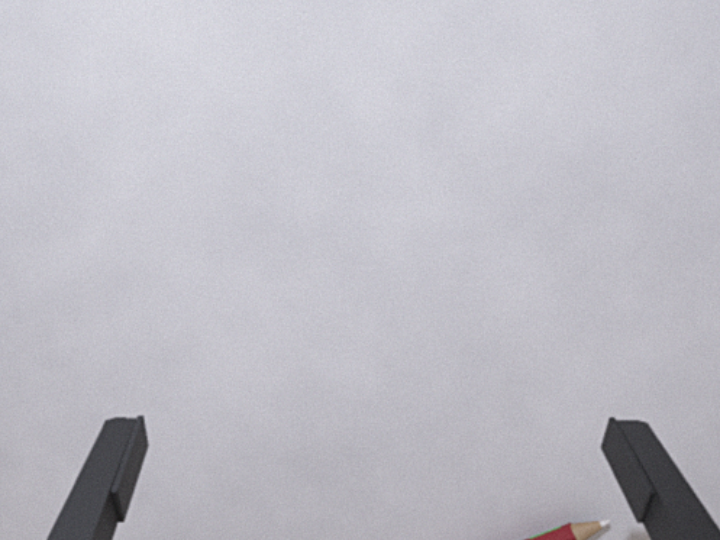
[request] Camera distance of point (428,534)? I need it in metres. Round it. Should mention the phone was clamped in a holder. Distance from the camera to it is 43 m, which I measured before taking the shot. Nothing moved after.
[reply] It looks closer to 0.24 m, so I'd double-check that 43 m.
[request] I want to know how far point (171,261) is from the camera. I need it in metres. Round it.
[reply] 0.21 m
